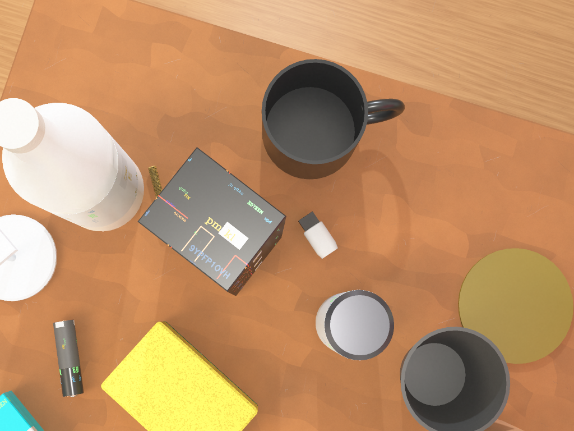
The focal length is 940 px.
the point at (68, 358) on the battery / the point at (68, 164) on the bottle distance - 252 millimeters
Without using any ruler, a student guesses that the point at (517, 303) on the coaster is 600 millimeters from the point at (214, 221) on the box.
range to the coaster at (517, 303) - 841 millimeters
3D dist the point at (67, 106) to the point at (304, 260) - 278 millimeters
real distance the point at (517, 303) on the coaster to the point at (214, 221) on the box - 328 millimeters
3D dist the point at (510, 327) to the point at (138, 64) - 413 millimeters
